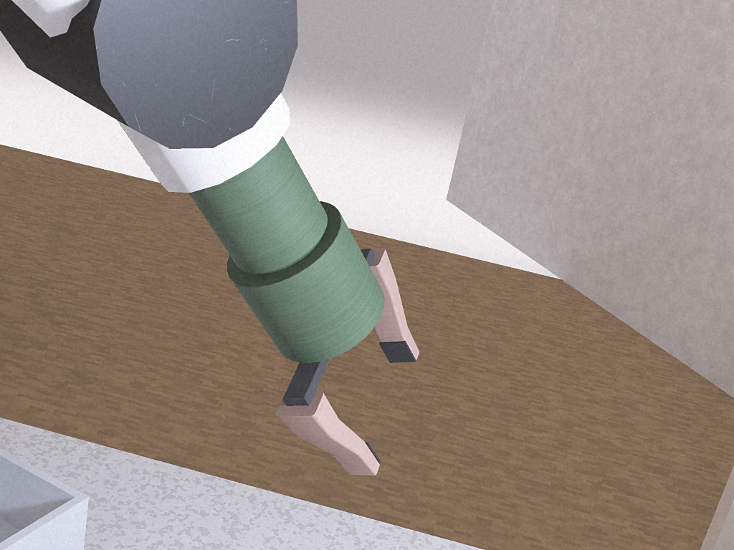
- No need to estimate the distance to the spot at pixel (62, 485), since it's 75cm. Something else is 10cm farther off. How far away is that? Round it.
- That would be 85cm.
